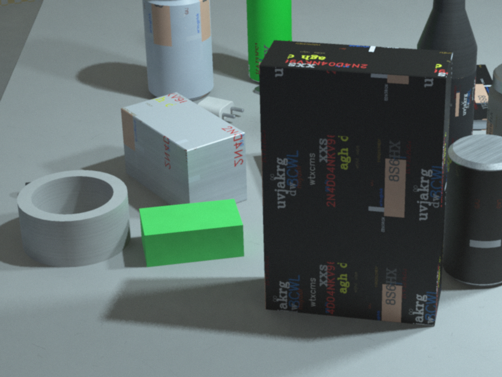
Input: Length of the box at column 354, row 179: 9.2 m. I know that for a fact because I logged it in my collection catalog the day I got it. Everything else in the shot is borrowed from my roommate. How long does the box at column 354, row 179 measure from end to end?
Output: About 9.2 inches, going by the photo. Is 9.2 m a typo?
